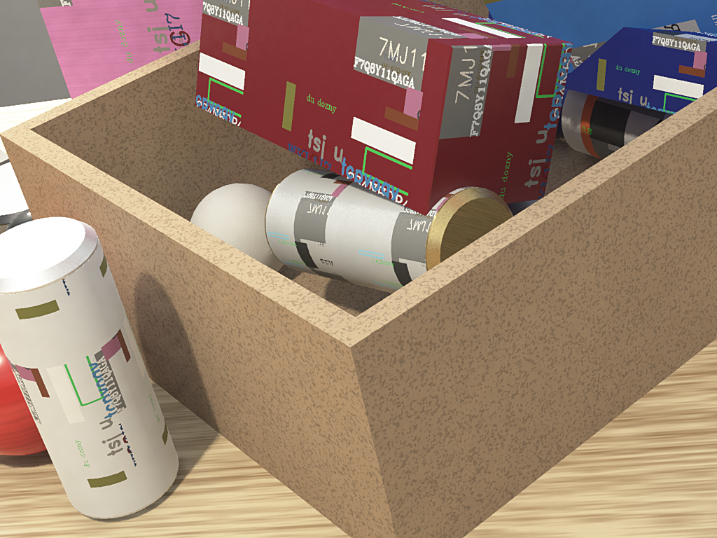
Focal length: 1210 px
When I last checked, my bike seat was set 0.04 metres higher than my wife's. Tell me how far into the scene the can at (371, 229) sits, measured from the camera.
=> About 0.54 metres.
